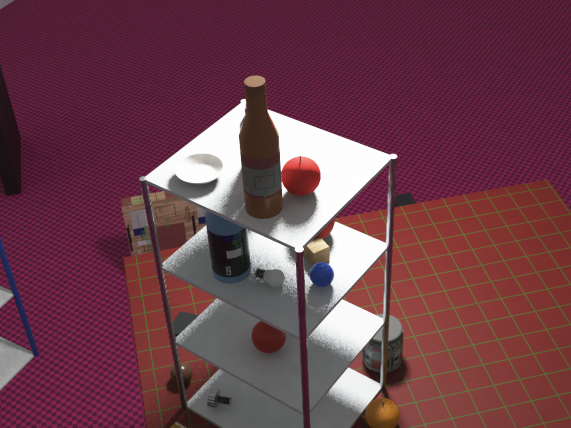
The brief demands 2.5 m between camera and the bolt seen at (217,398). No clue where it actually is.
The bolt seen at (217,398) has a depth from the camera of 1.86 m.
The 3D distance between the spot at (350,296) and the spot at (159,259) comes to 0.64 m.
